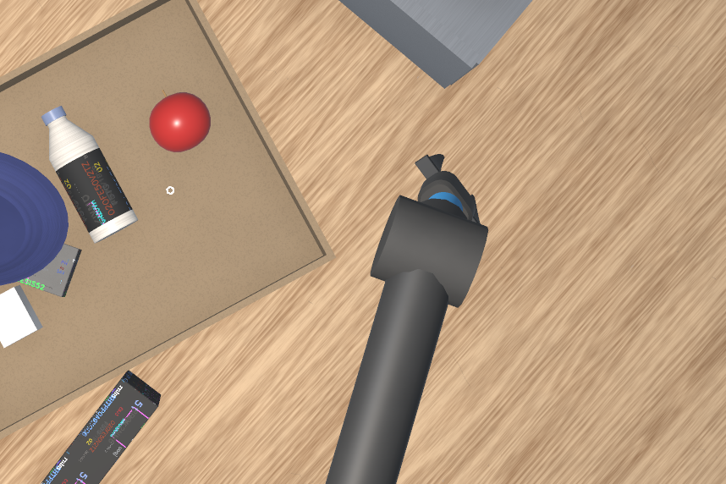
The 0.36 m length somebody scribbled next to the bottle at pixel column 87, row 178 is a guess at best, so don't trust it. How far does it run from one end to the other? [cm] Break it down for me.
Distance ~ 290.3 cm
Opposite edges: (50, 110), (116, 231)
Span in pixels = sqrt((116 - 50)**2 + (231 - 110)**2) = 138 px
Focal length ~ 2300 px
Actual span = distance * span in pixels / focal length = 290.3 * 138 / 2300 = 17.4 cm
